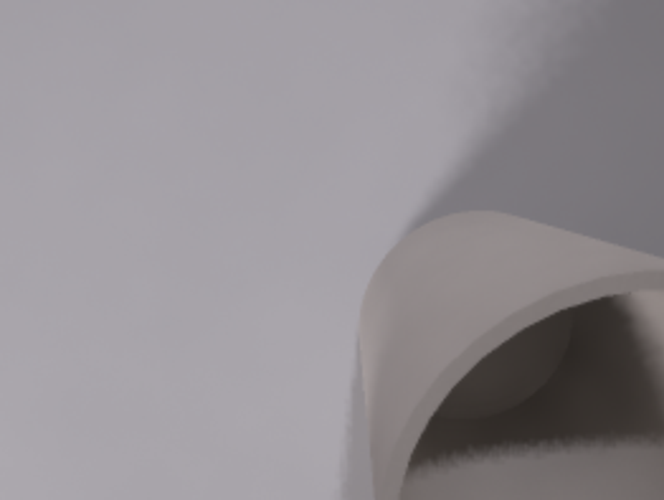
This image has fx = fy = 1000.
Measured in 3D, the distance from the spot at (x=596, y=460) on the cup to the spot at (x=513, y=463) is 20 mm.
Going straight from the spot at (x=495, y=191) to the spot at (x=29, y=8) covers 112 mm.
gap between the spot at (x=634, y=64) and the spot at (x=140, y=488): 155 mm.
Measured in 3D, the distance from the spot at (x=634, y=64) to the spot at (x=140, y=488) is 155 mm.
